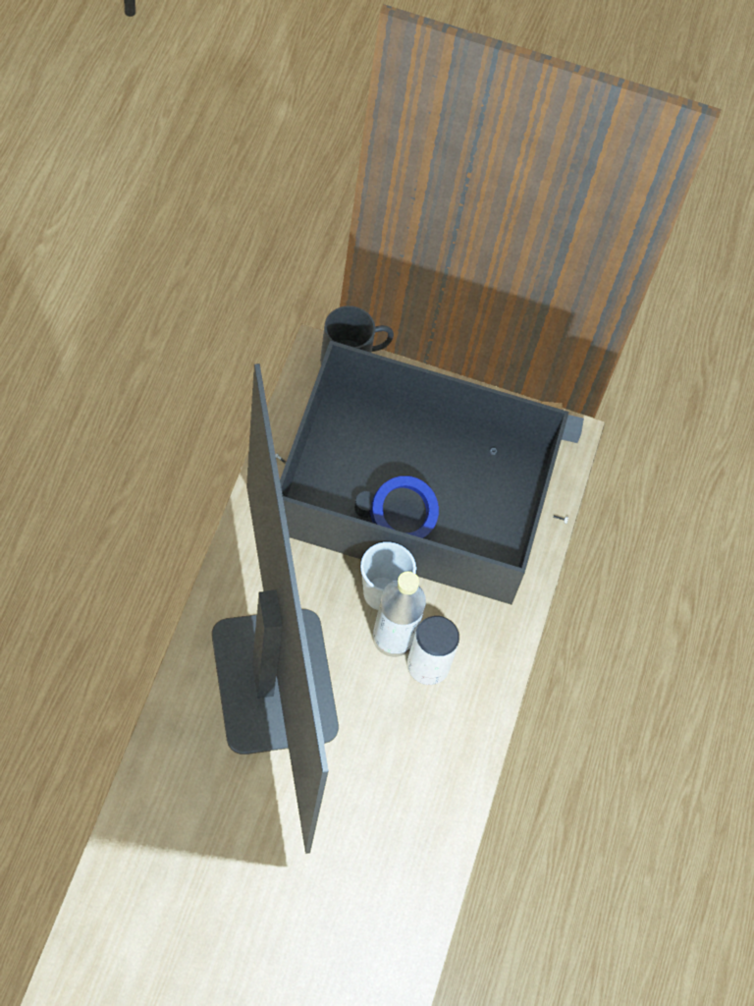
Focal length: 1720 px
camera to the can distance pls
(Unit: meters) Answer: around 2.54 m
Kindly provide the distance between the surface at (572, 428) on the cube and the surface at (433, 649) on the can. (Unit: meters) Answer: around 0.51 m
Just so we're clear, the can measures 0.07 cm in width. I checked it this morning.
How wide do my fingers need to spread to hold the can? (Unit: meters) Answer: It looks closer to 0.07 m, so I'd double-check that 0.07 cm.
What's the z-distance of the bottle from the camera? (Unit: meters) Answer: around 2.52 m
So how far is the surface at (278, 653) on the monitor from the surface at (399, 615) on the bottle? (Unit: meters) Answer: around 0.2 m
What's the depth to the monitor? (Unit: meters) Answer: around 2.45 m
